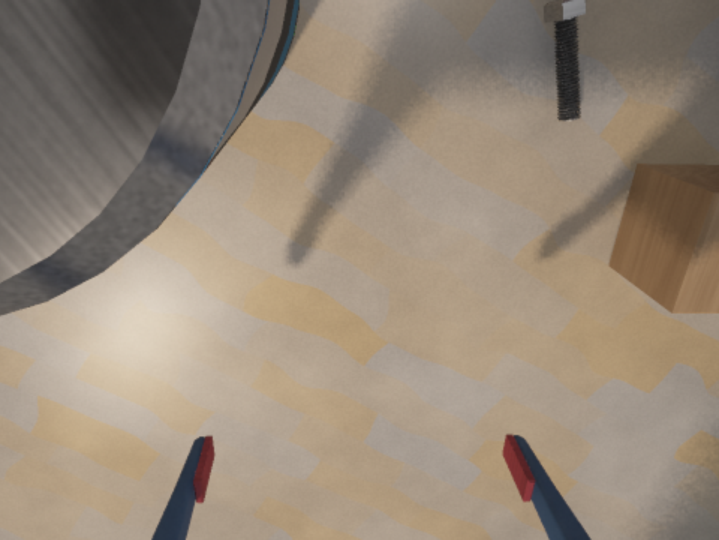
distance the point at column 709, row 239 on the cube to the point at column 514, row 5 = 77 millimeters
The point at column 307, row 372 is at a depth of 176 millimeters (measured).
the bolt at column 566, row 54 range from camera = 135 millimeters
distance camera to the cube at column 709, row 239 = 131 millimeters
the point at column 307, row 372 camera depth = 176 millimeters
